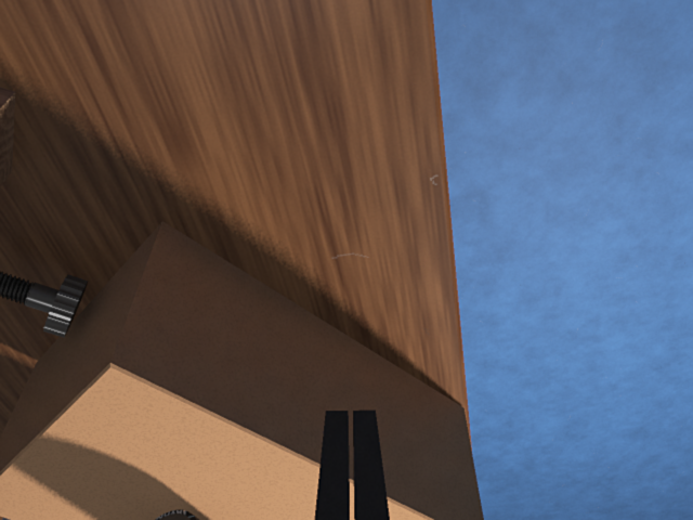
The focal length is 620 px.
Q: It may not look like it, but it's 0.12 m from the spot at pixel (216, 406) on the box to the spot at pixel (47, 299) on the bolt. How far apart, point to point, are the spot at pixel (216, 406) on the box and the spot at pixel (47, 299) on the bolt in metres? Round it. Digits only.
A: 0.12
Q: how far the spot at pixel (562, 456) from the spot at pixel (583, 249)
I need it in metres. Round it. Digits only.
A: 1.04
